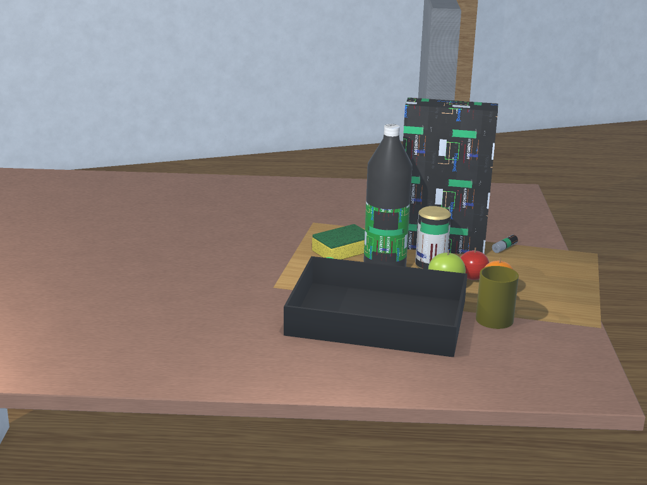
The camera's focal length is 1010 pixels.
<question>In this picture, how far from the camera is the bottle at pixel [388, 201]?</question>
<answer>198 cm</answer>
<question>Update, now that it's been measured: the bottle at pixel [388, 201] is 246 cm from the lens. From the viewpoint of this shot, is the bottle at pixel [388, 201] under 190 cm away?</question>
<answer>No</answer>
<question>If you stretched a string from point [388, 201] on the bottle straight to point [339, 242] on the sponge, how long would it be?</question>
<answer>23 cm</answer>
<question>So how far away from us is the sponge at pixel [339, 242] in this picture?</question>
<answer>264 cm</answer>
